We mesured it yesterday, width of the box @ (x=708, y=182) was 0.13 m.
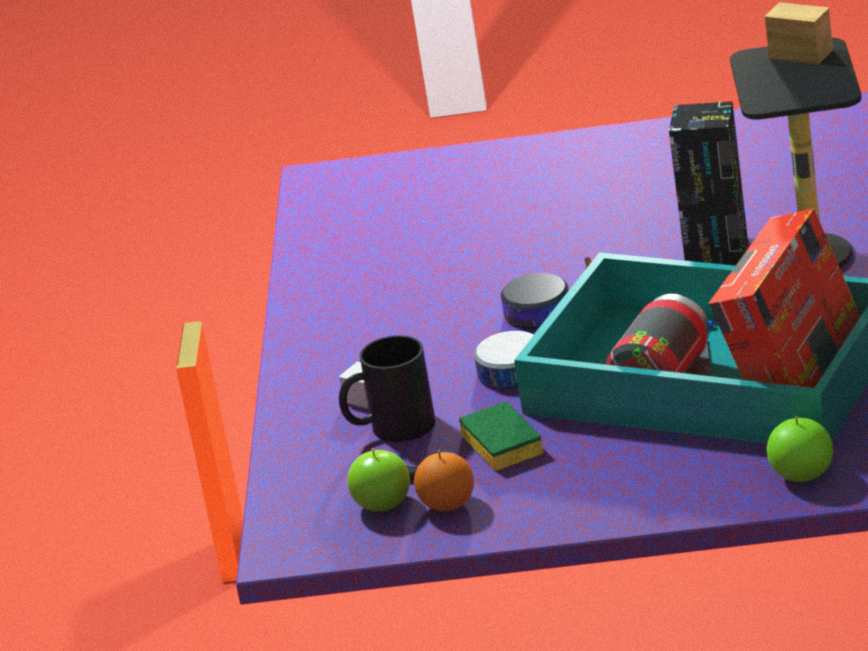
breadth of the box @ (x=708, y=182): 0.13 m.
